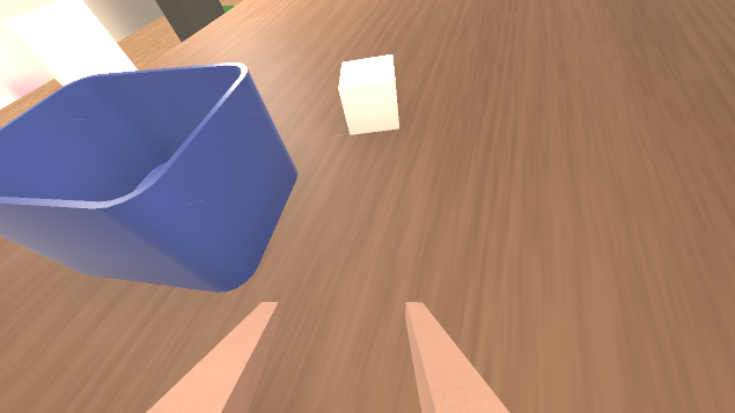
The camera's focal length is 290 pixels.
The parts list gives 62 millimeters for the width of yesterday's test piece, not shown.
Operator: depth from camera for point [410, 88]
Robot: The depth of point [410, 88] is 274 millimeters.
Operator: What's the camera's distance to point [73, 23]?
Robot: Point [73, 23] sits 1643 millimeters from the camera.
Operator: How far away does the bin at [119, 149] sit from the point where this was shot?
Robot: The bin at [119, 149] has a depth from the camera of 228 millimeters.
